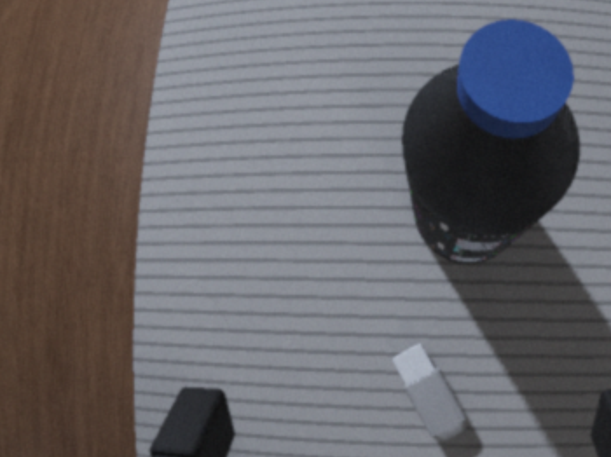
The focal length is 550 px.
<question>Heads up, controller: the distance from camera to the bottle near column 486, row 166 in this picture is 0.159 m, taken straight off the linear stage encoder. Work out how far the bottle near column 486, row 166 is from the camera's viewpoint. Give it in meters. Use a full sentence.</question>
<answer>The bottle near column 486, row 166 is at a depth of 0.159 m.</answer>
